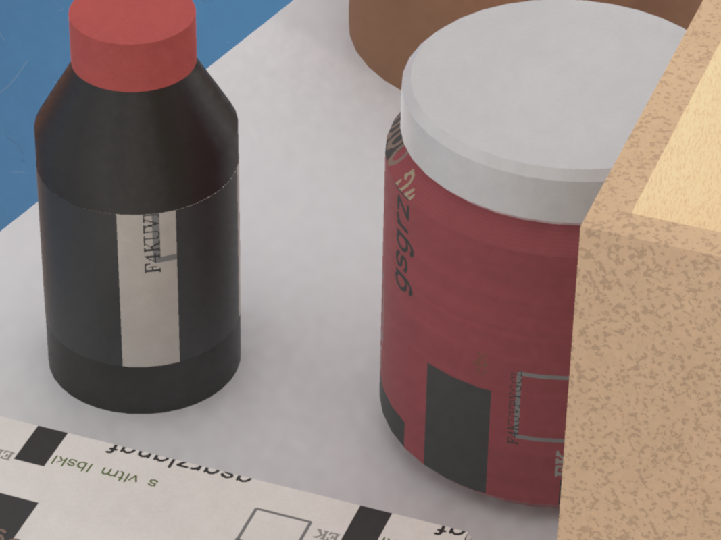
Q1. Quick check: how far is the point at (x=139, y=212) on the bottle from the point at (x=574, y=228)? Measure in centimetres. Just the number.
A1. 10.8

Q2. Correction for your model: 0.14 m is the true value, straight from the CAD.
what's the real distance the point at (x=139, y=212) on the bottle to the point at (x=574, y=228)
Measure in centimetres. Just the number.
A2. 14

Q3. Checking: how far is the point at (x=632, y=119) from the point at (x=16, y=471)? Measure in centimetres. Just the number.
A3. 21.1

